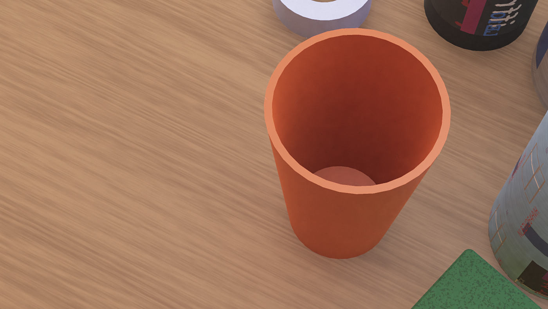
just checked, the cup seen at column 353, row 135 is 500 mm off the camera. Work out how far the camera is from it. 500 mm
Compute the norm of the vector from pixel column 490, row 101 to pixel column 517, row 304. approx. 147 mm
